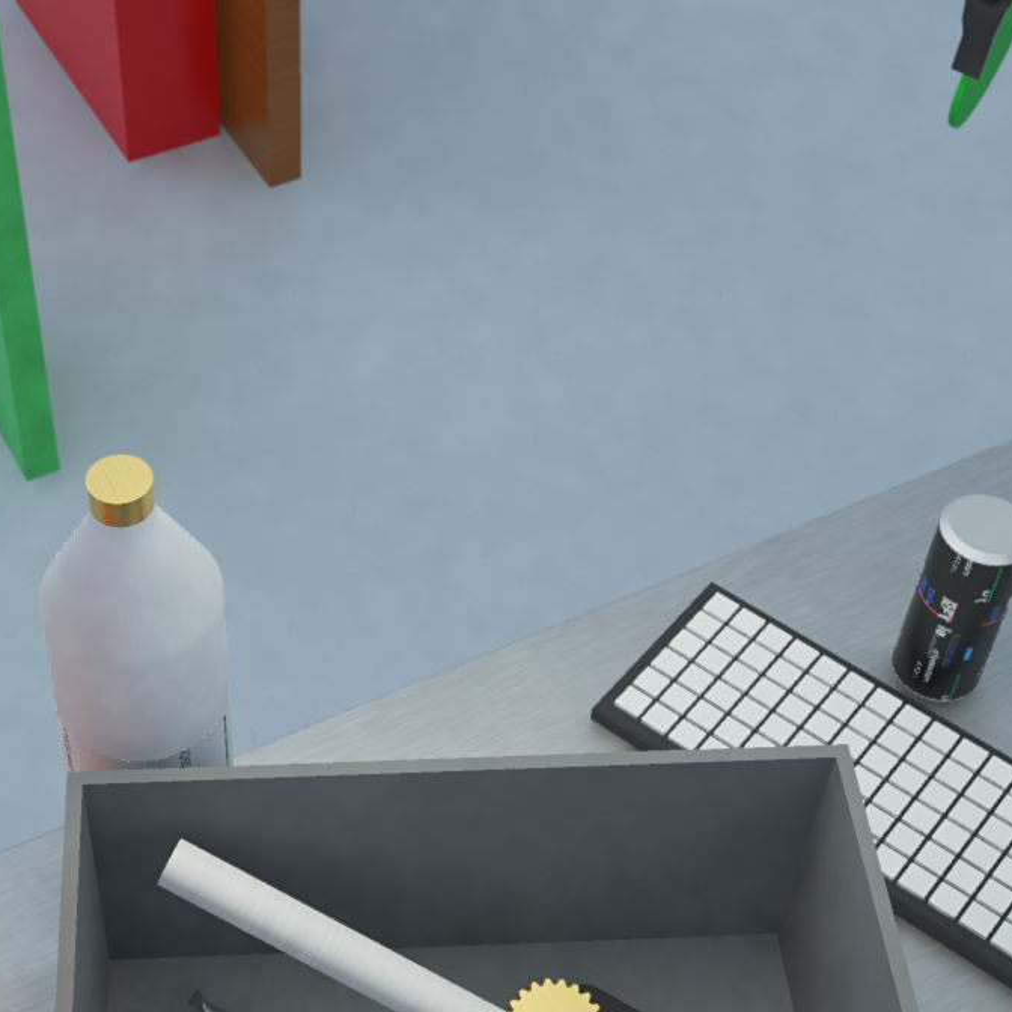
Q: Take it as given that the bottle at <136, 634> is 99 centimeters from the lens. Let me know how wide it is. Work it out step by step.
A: Distance from the camera ≈ 99.0 cm (your figure)
Edge pixels: (42, 618), (223, 607)
Span in the image = √((223 − 42)² + (618 − 607)²) = 181 px
Focal length ≈ 1990 px
True span = distance from the camera × span in the image ÷ focal length = 99.0 × 181 ÷ 1990 = 9.0 cm
